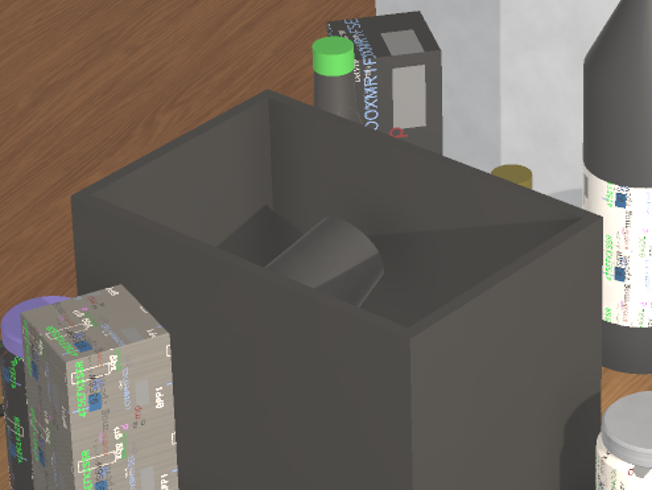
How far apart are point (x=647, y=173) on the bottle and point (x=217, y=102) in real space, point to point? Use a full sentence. As the crow flies, point (x=647, y=173) on the bottle to point (x=217, y=102) is 8 feet.
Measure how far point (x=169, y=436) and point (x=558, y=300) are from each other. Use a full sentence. The straight-line distance between point (x=169, y=436) and point (x=558, y=300) is 1 foot.
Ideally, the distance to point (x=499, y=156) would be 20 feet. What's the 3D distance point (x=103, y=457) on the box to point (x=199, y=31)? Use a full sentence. As the crow flies, point (x=103, y=457) on the box to point (x=199, y=31) is 9 feet.
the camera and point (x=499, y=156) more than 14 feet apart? no
